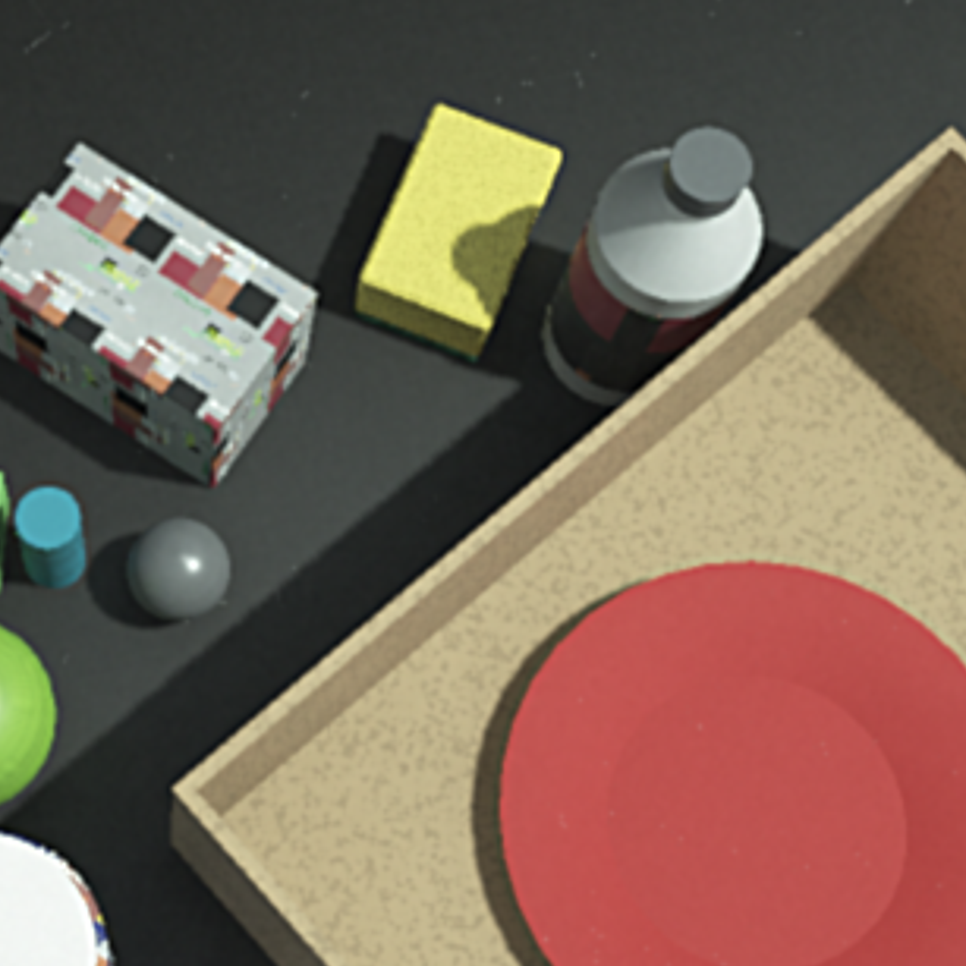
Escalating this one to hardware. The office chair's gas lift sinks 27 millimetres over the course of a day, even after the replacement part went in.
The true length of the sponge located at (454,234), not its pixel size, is 96 millimetres.
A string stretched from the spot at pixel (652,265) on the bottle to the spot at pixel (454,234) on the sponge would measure 113 millimetres.
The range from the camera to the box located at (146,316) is 773 millimetres.
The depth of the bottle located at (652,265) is 734 millimetres.
